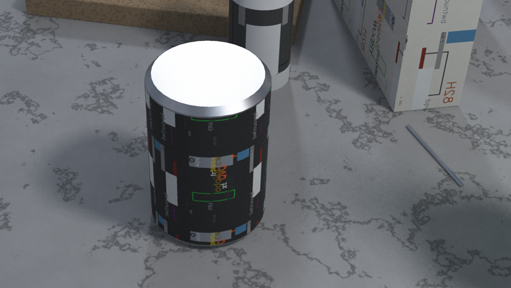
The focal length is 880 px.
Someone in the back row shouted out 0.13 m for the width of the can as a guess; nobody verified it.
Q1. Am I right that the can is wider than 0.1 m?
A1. no

